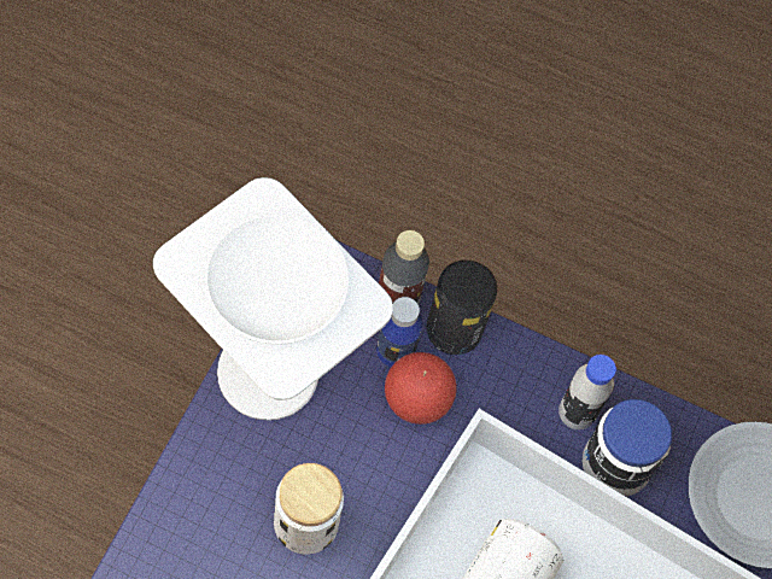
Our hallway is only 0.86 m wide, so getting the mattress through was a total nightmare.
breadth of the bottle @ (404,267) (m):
0.05
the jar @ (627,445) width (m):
0.08
